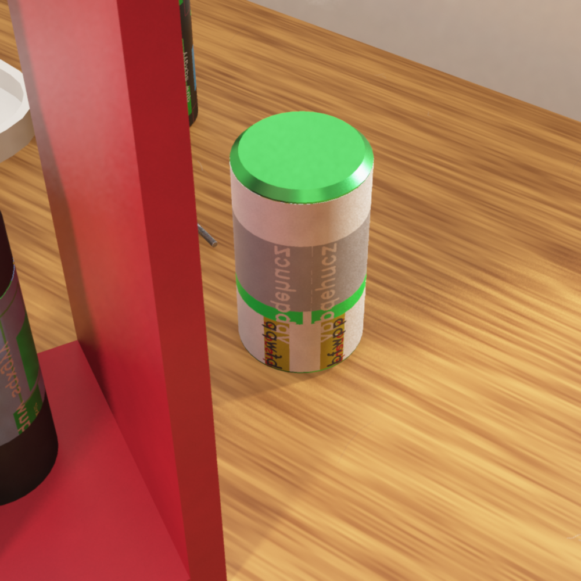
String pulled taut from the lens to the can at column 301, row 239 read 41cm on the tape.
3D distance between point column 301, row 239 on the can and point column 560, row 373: 13.6cm.
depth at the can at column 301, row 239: 41cm.
